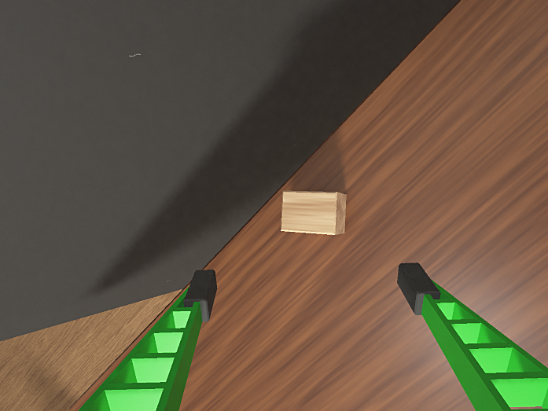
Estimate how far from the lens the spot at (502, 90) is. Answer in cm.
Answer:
22.5
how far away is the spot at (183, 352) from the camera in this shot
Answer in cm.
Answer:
10.4
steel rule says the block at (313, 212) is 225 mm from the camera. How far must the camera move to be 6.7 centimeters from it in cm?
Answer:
15.8
